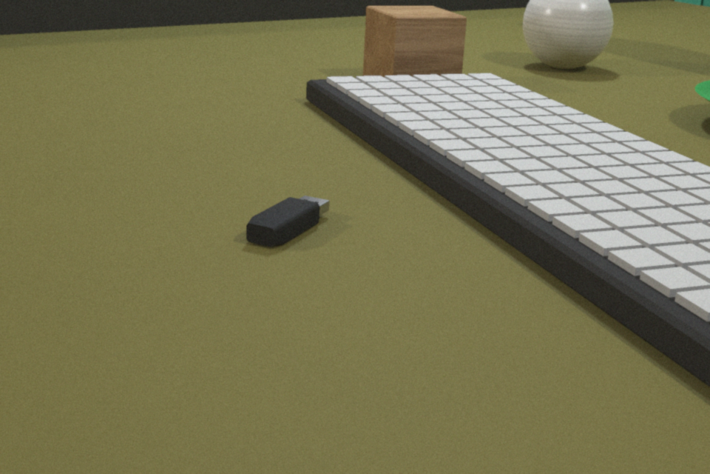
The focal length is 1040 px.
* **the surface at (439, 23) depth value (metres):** 0.67
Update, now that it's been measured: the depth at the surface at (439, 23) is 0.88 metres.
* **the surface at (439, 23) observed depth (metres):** 0.88
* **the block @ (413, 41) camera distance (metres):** 0.88
